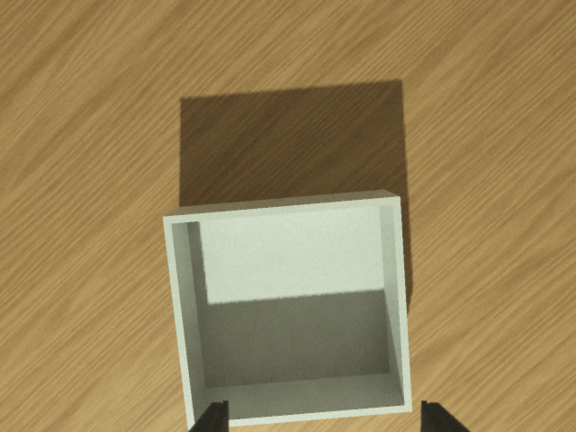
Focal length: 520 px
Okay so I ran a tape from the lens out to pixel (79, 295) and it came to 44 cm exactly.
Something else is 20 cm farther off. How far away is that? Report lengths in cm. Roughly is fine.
64 cm.
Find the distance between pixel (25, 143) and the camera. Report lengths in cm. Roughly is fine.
Around 42 cm.
